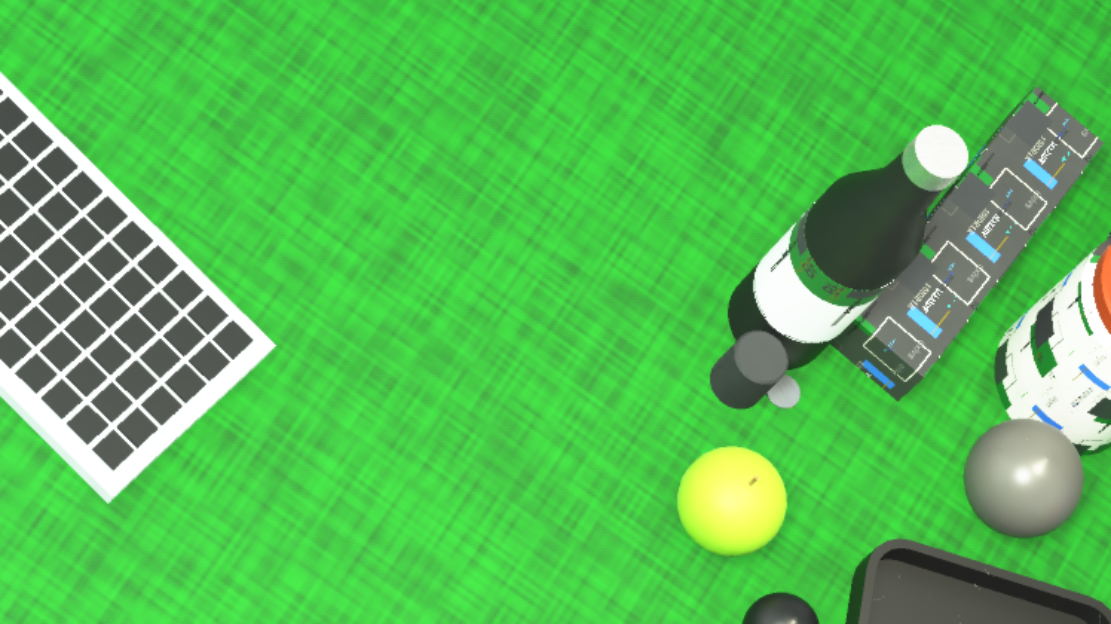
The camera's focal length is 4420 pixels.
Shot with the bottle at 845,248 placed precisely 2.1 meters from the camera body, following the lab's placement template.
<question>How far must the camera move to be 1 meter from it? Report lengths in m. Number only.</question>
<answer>1.1</answer>
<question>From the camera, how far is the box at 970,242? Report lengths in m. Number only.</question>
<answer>2.2</answer>
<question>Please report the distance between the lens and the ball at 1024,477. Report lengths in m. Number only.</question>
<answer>2.2</answer>
